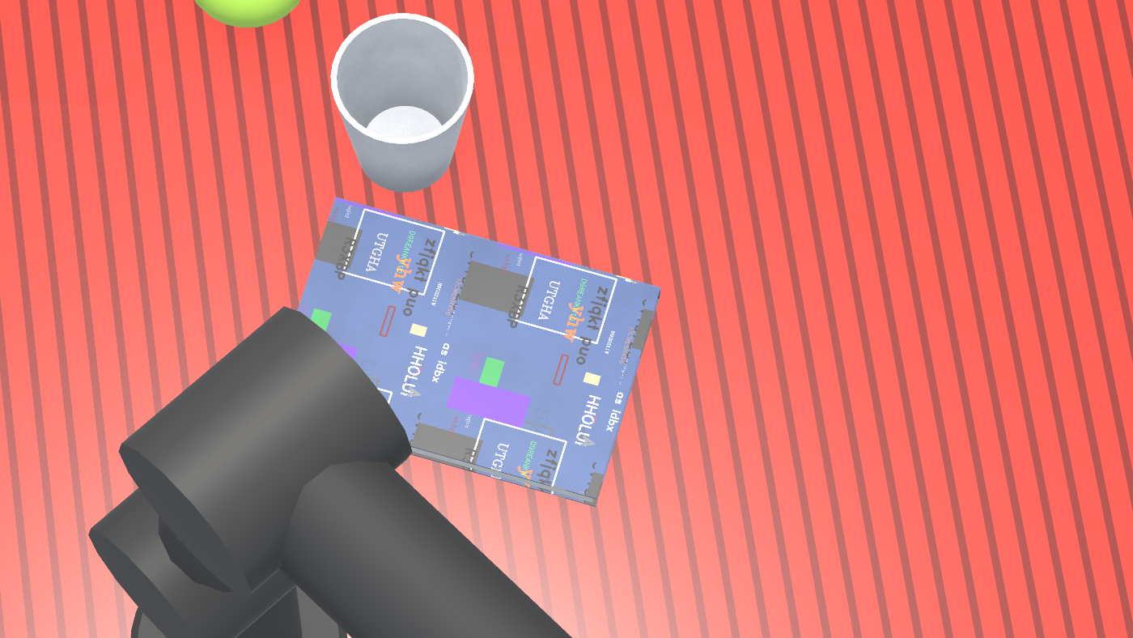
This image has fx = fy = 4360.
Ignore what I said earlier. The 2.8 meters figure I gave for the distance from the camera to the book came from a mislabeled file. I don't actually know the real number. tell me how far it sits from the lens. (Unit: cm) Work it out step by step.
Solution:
Actual size ≈ 12.1 cm
Edge pixels: (433, 461), (496, 241)
Apparent size = √((496 - 433)² + (461 - 241)²) = 229 px
Depth = focal length · actual size / apparent size = 4360 · 12.1 / 229 = 230.4 cm
